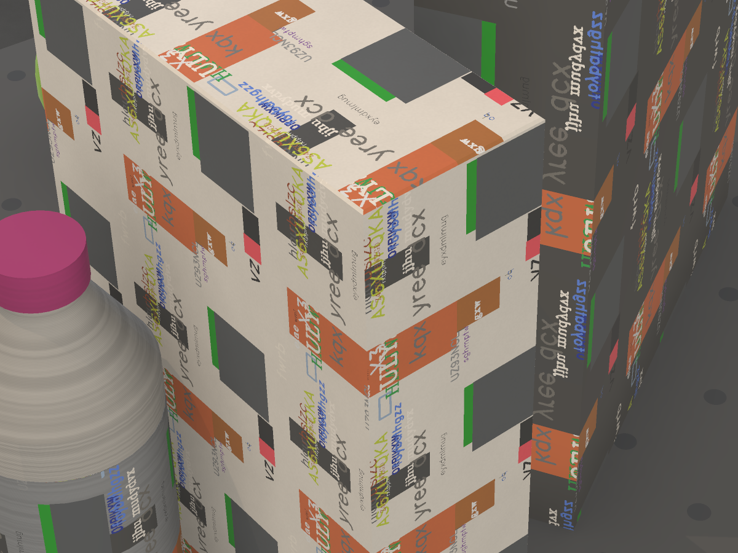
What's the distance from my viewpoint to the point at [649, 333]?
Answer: 76.4 centimetres
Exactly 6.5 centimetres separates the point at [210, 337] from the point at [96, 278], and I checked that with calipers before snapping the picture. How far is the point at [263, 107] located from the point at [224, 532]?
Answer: 17.8 centimetres
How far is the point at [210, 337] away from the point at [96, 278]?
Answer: 6.5 centimetres
